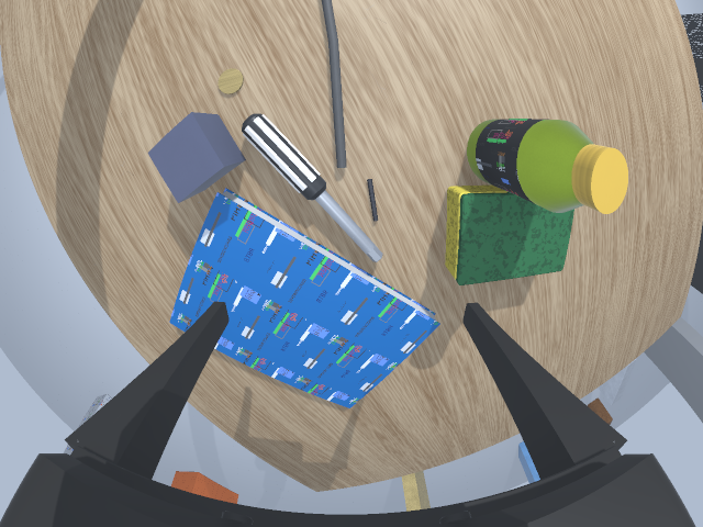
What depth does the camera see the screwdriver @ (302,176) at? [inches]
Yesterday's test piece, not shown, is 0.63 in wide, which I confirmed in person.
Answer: 6.8
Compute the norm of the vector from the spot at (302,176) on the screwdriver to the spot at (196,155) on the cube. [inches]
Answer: 2.7
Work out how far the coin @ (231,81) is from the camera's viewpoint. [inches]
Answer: 6.1
